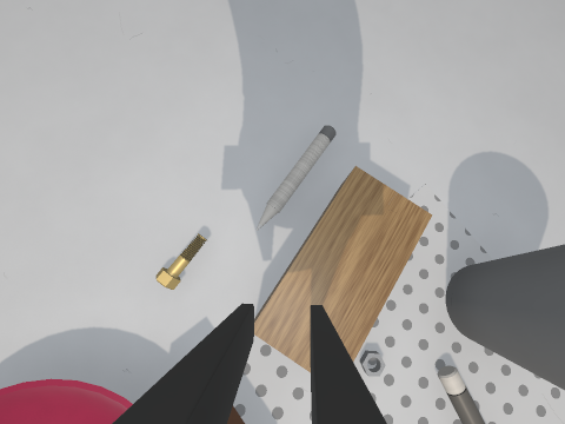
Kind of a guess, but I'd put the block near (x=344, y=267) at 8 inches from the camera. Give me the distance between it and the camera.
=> ~6 inches
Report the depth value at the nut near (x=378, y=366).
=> ~7 inches
